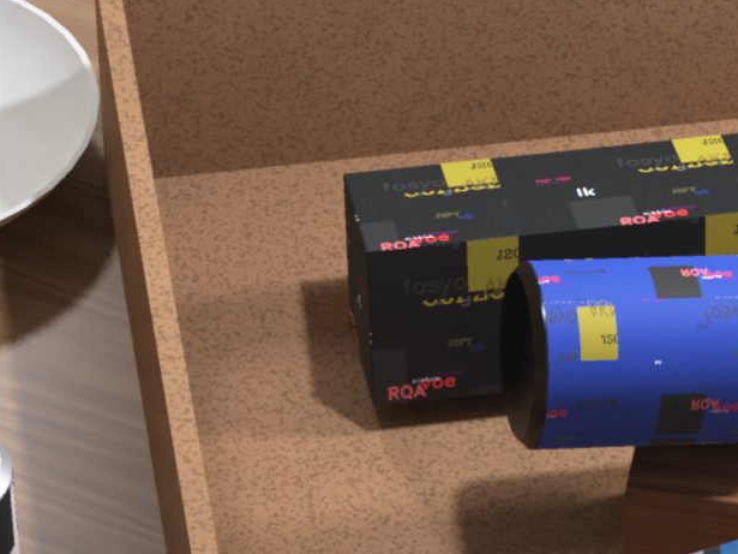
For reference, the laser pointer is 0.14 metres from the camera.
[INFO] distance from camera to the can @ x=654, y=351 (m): 1.65
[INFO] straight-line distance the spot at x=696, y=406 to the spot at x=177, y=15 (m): 0.33
